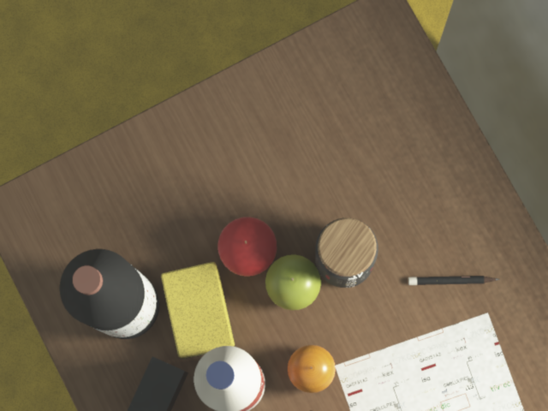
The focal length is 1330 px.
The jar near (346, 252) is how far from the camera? 5.3 feet.
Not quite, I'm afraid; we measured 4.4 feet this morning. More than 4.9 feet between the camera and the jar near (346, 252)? No.
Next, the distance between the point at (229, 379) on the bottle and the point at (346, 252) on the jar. 0.7 feet.
